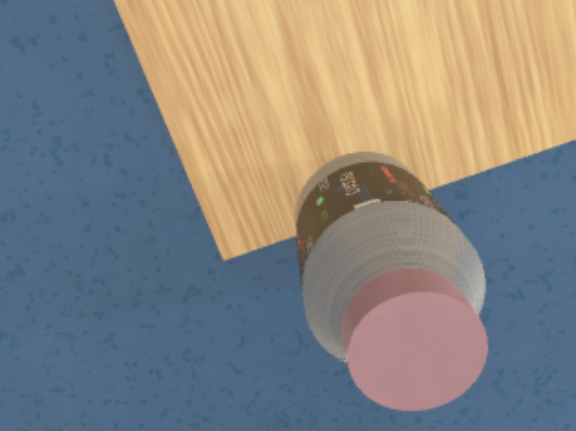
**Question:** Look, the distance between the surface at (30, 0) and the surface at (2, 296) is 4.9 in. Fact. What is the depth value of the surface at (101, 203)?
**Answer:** approx. 10.5 in

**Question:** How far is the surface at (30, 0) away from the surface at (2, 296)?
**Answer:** 4.9 in

